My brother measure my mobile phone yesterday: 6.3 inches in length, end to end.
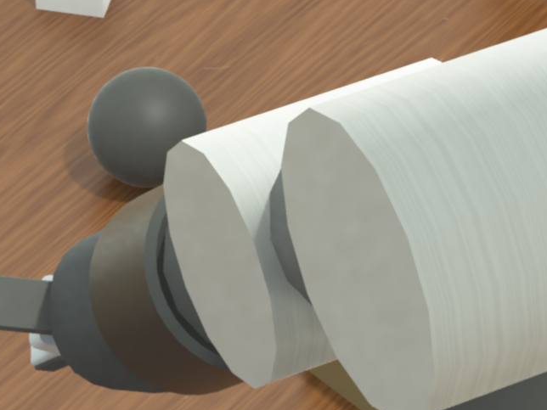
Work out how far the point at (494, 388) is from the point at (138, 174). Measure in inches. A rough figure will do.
about 30 inches
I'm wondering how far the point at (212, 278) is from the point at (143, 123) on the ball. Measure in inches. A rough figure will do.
about 20 inches
